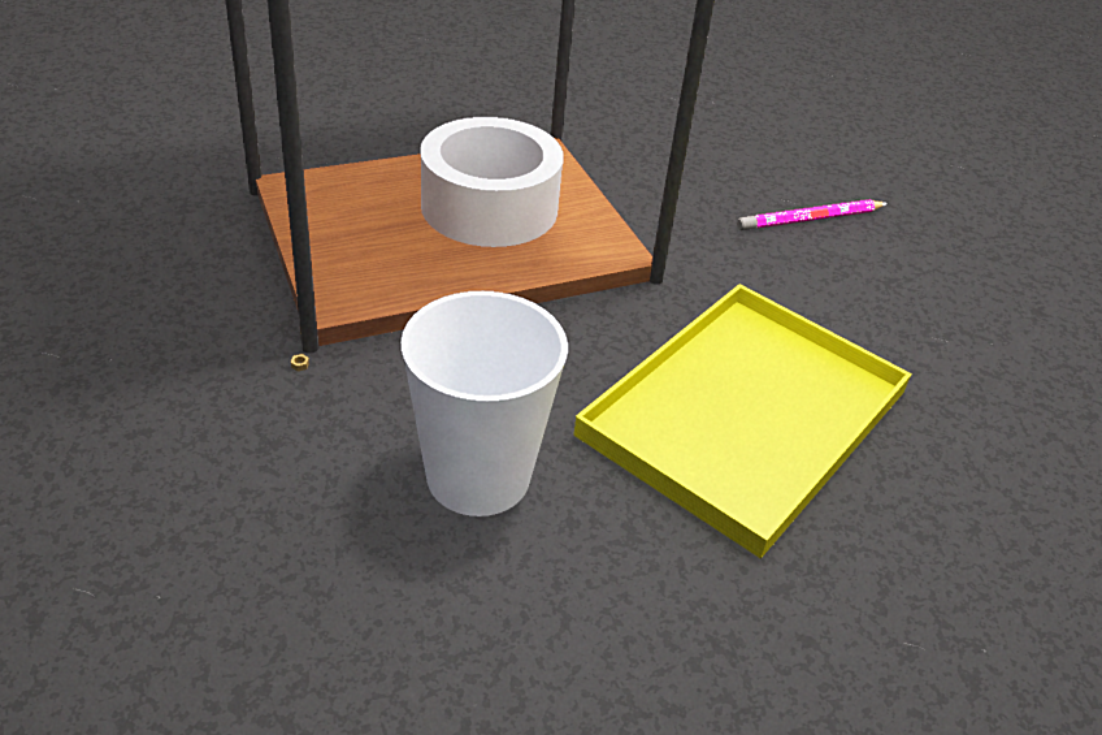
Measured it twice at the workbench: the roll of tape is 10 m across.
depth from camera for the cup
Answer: 57 cm
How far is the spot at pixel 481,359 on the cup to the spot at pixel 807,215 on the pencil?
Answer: 36 cm
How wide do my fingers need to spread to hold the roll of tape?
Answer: It looks closer to 10 cm, so I'd double-check that 10 m.
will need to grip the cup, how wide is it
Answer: 7 cm
